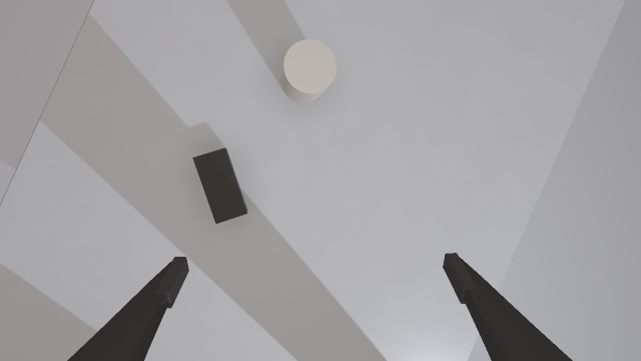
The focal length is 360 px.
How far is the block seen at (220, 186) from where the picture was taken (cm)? 42.3 centimeters.
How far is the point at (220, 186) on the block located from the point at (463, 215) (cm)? 32.6 centimeters.
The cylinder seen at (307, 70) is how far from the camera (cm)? 39 centimeters.
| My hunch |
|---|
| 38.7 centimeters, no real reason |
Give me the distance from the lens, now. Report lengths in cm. 39 centimeters.
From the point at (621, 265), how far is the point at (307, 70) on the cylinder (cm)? 193.4 centimeters.
